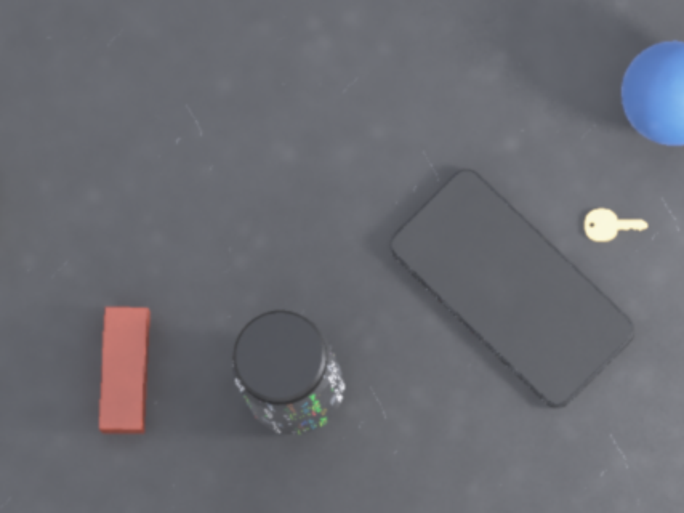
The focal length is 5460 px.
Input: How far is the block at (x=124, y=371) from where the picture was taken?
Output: 3.49 metres
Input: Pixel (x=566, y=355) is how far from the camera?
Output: 3.48 metres
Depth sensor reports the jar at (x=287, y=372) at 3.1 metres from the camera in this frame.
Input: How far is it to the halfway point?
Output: 1.55 metres
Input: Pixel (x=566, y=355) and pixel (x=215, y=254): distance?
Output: 0.22 metres
